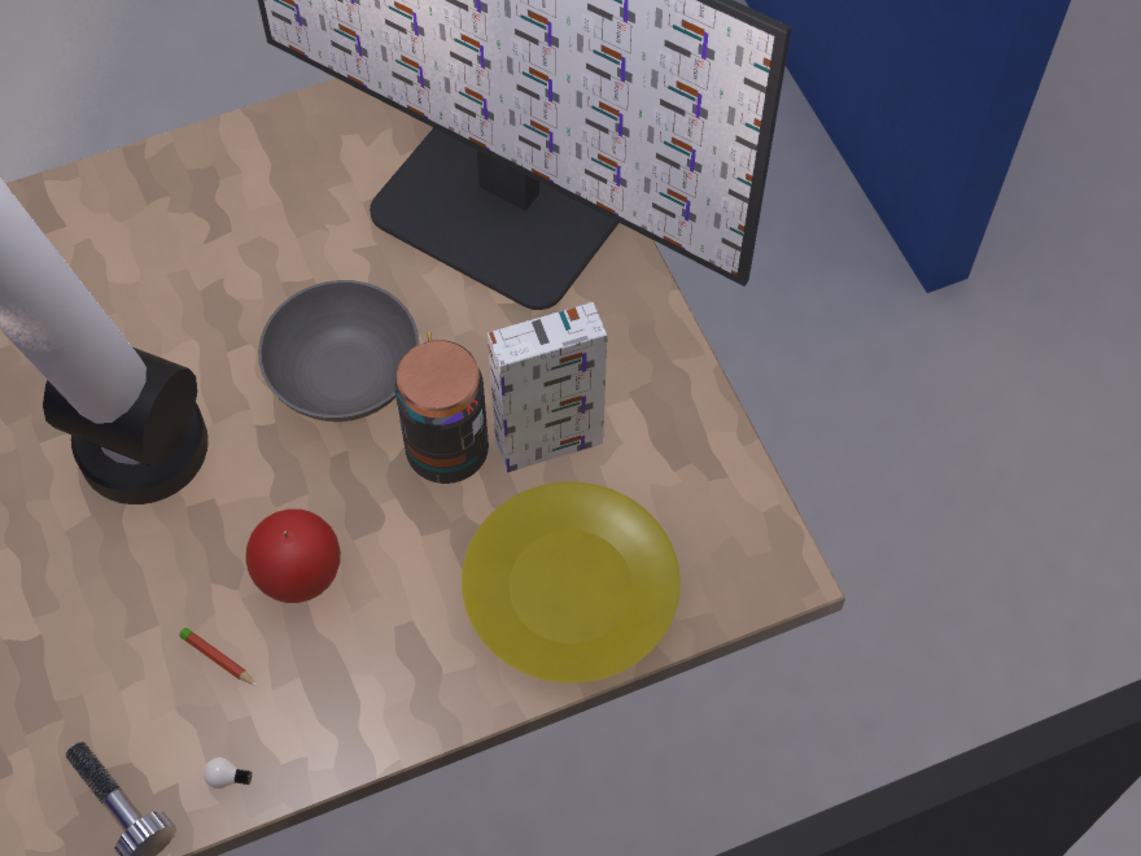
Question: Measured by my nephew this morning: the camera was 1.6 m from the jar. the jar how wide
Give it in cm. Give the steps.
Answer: Depth = 160.0 cm (given)
Opposite edges: (399, 417), (484, 406)
Apparent span = √((484 − 399)² + (417 − 406)²) = 86 px
Focal length ≈ 1700 px
Real span = depth × apparent span / focal length = 160.0 × 86 / 1700 = 8.1 cm
